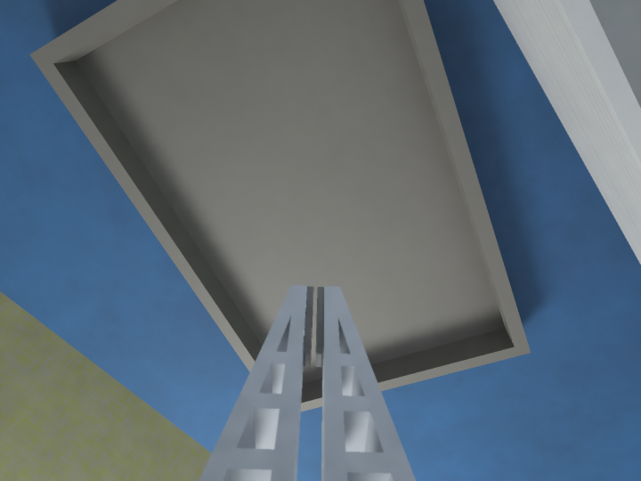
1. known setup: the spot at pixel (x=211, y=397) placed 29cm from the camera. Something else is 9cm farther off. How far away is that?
38cm
